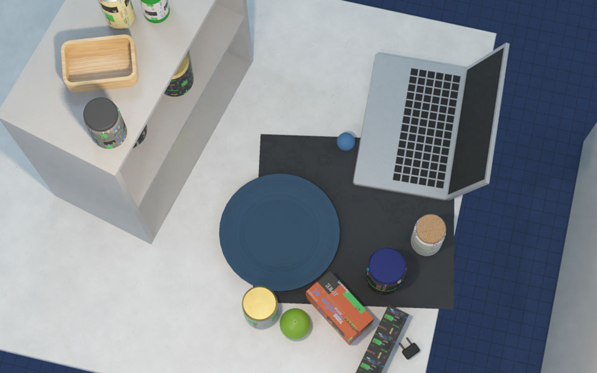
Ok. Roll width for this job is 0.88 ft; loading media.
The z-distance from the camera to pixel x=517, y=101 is 11.6 ft.
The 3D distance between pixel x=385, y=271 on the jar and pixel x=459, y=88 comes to 1.6 ft.
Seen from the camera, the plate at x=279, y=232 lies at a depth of 9.2 ft.
